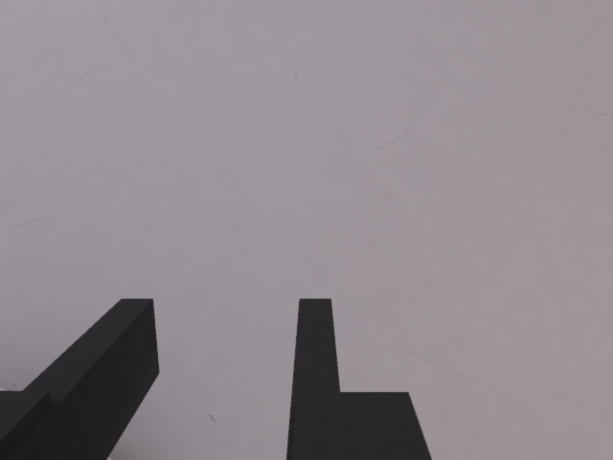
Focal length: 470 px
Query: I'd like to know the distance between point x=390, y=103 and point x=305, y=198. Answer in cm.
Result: 7.2
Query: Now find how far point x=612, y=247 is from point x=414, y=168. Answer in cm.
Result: 14
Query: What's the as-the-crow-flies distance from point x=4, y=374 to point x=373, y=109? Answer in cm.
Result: 22.9
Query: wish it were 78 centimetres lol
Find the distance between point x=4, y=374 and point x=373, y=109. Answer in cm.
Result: 22.9
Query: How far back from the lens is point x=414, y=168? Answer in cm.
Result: 26.5
